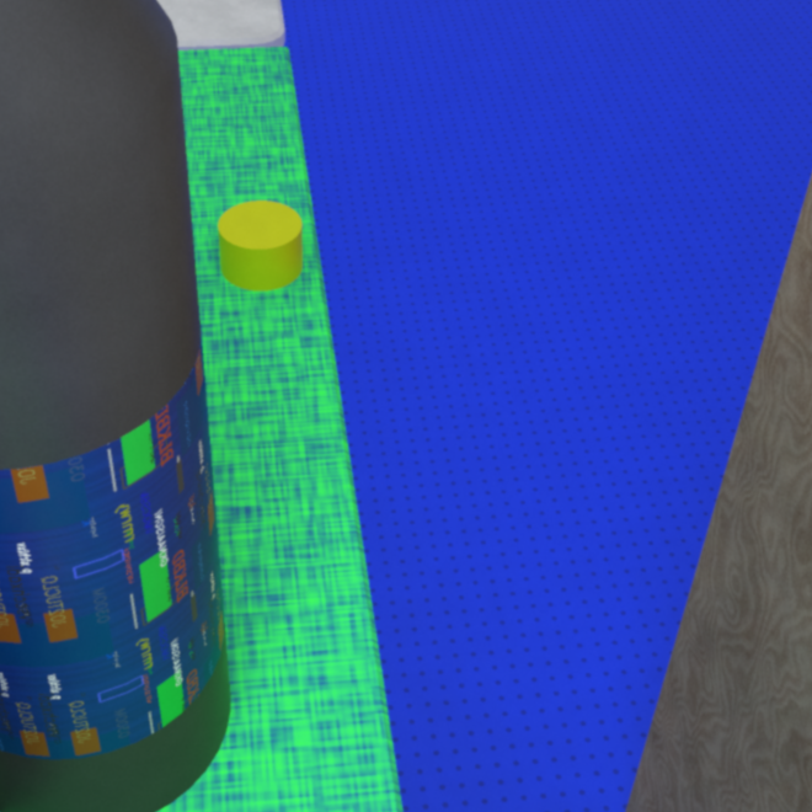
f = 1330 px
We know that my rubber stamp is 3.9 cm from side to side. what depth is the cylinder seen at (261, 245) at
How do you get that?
True size ~ 3.6 cm
Endpoints: (219, 246), (302, 246)
Size in the image = 302 - 219 = 83 px
Distance from the camera = focal length * true size / size in the image = 1330 * 3.6 / 83 = 57.7 cm
